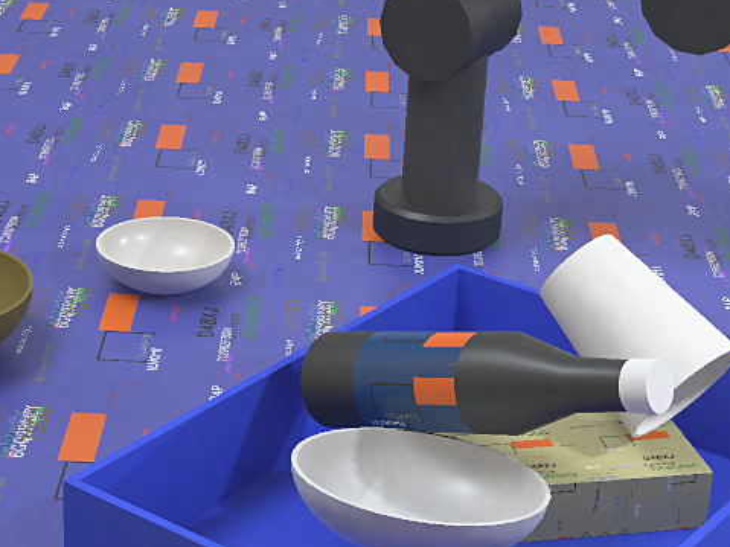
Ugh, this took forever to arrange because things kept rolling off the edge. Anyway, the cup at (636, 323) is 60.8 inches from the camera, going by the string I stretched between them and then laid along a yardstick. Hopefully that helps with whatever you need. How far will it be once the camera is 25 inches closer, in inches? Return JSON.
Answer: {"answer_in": 35.8}
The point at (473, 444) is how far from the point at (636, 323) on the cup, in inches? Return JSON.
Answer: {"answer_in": 6.6}
